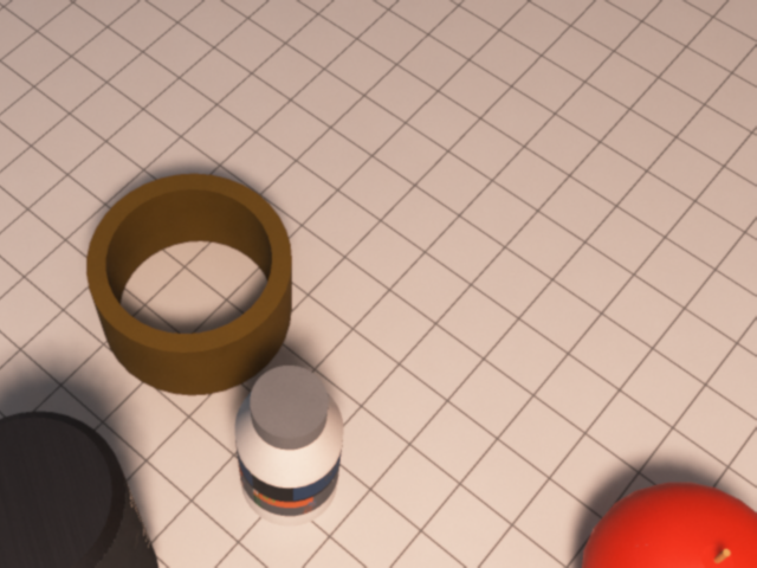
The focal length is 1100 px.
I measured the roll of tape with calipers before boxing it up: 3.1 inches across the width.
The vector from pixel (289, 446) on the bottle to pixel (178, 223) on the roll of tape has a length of 5.5 inches.
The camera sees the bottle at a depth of 14.3 inches.
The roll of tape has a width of 3.1 inches.
